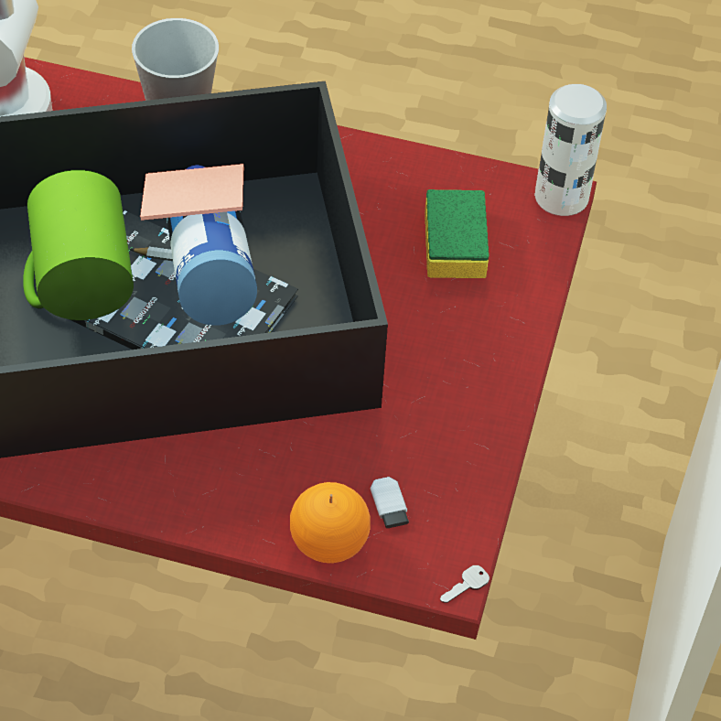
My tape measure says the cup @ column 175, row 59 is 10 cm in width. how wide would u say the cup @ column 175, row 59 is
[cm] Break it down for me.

Real span = 10.0 cm (as stated)
Answer: 10.0 cm
